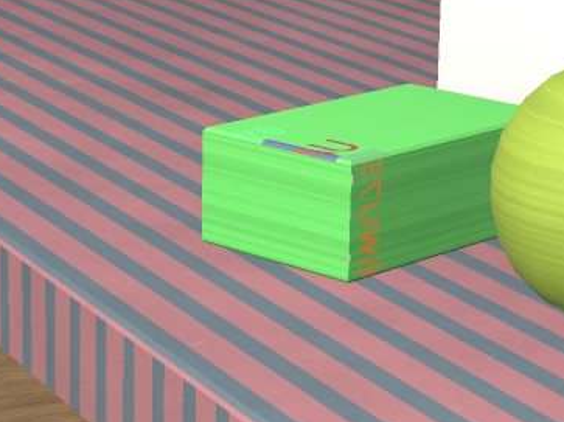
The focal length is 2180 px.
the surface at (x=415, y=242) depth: 0.5 m.
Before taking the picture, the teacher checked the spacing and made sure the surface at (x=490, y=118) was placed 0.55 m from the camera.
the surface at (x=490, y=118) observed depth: 0.55 m.
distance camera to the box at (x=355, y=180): 0.51 m.
